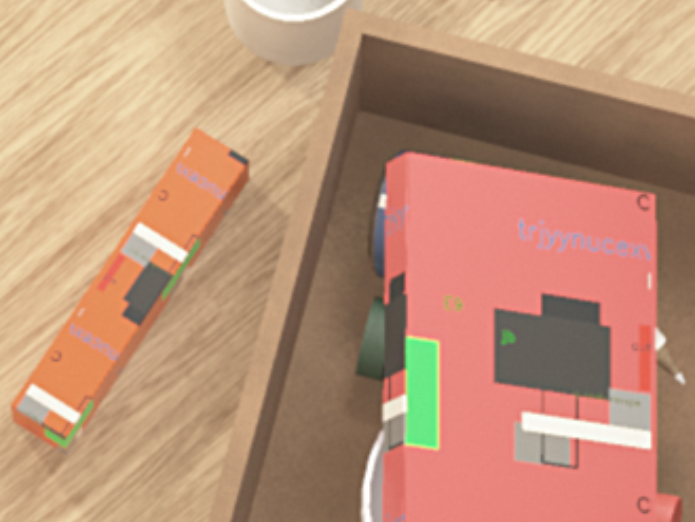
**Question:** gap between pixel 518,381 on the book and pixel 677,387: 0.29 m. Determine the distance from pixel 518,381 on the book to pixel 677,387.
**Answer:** 0.29 m.

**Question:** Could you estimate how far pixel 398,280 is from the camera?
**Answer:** About 5.16 m.

